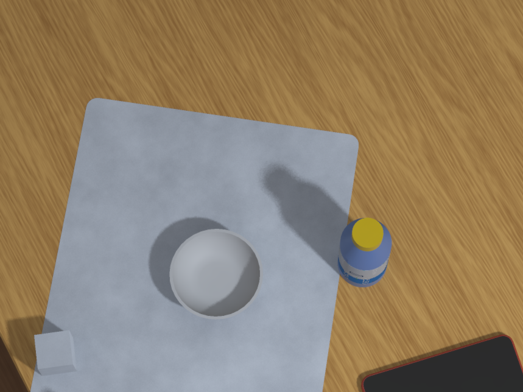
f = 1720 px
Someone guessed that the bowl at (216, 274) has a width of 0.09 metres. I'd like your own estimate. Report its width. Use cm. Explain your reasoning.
Distance ≈ 172.8 cm
Opposite edges: (183, 306), (248, 241)
Span in pixels = √((248 - 183)² + (306 - 241)²) = 92 px
Actual span = distance × span in pixels / focal length = 172.8 × 92 / 1720 = 9.2 cm
